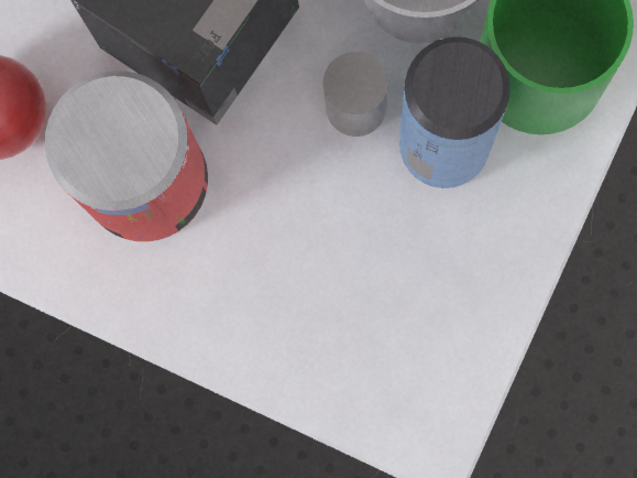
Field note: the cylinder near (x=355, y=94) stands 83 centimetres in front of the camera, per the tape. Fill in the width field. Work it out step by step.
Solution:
Depth ≈ 83.0 cm (as stated)
Edge pixels: (325, 94), (386, 94)
Apparent size = 386 - 325 = 61 px
Focal length ≈ 1500 px
True size = depth * apparent size / focal length = 83.0 * 61 / 1500 = 3.4 cm
